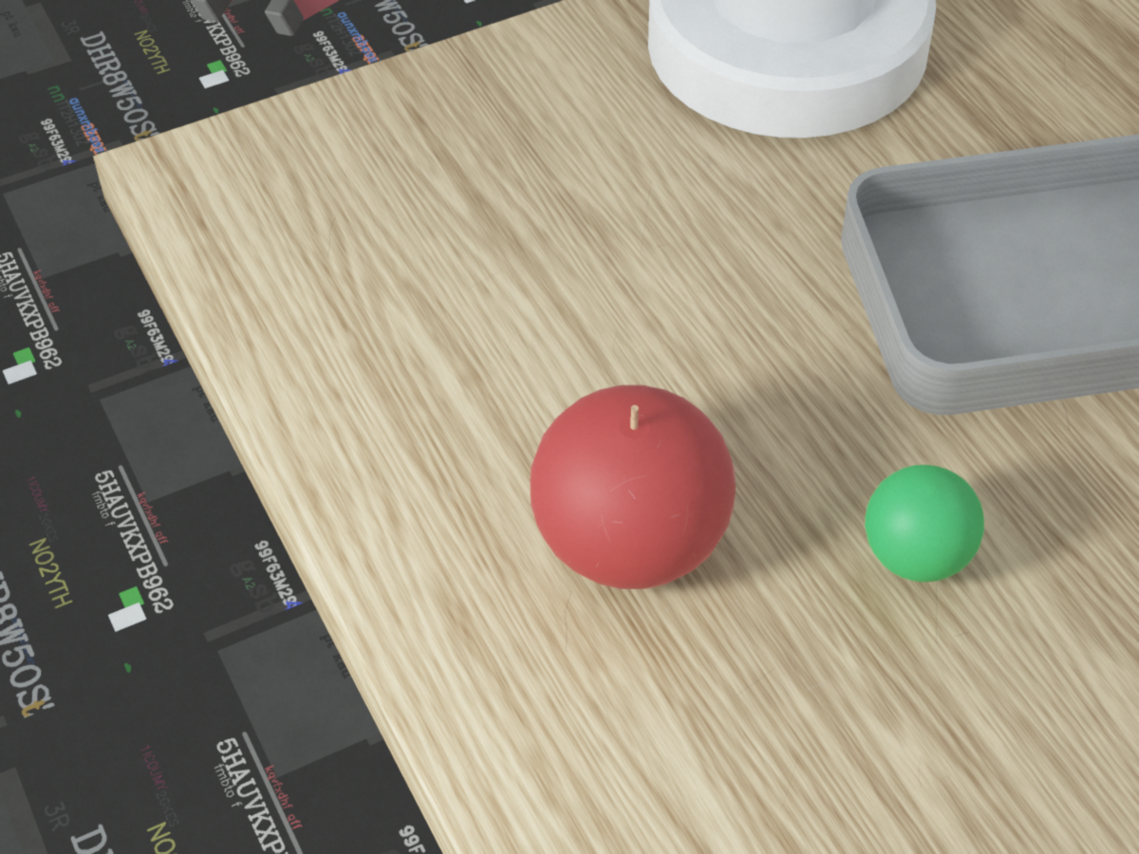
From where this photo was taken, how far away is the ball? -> 67.5 centimetres
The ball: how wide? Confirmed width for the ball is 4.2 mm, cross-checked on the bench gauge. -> I think there's been a mix-up: it looks like 4.2 centimetres, not 4.2 mm.
